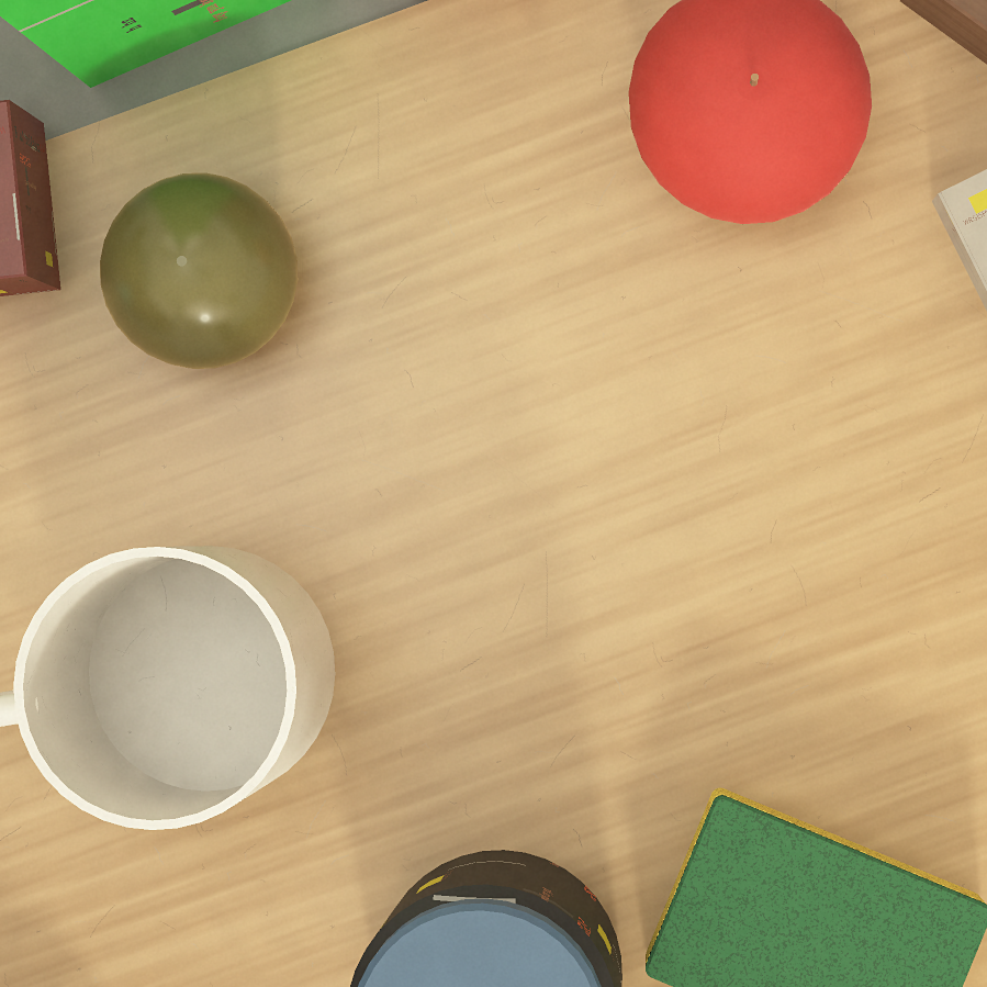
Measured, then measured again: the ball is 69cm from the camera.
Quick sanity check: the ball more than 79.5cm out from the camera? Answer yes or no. no
